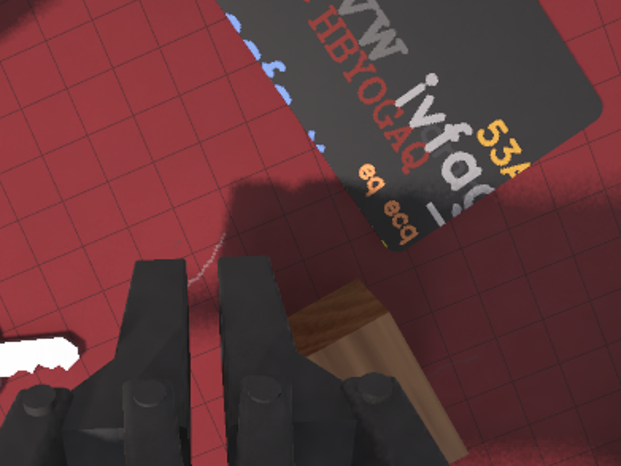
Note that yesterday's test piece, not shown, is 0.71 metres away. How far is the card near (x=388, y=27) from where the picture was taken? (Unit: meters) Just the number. 0.168
